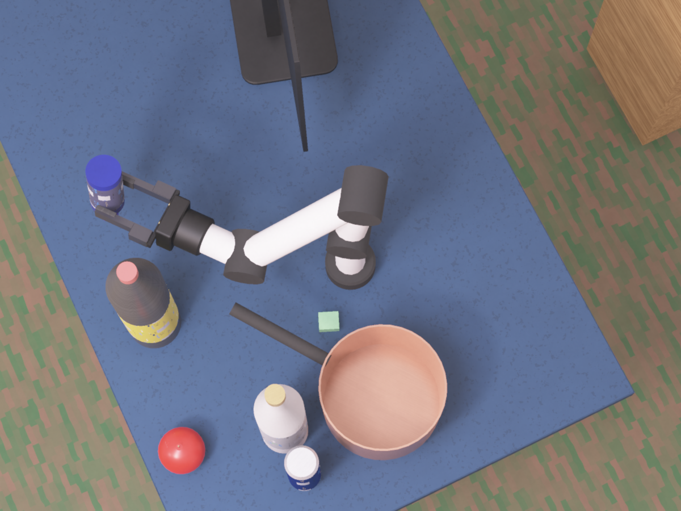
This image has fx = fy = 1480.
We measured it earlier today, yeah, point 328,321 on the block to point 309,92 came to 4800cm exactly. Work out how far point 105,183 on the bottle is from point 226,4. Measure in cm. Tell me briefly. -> approx 54cm
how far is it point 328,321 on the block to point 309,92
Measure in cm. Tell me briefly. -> About 42cm, going by the photo. Is 4800cm a typo?
